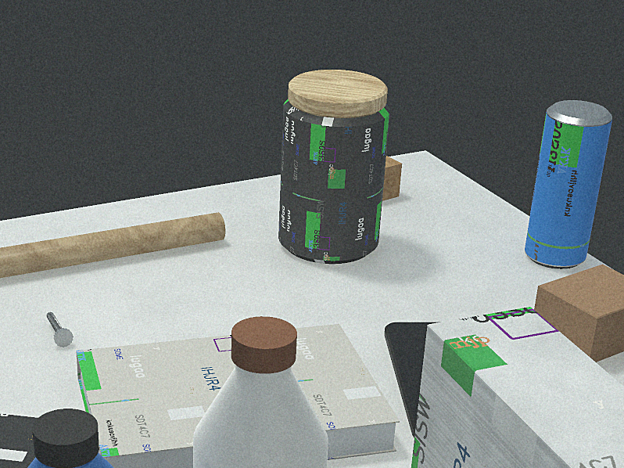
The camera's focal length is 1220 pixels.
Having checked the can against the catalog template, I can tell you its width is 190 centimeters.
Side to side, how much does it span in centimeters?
I think there's been a mix-up: it looks like 5.2 centimeters, not 190 centimeters.
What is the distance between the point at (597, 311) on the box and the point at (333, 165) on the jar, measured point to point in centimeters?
~24.4 centimeters
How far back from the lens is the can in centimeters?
~100.8 centimeters
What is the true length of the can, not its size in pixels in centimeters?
~13.9 centimeters
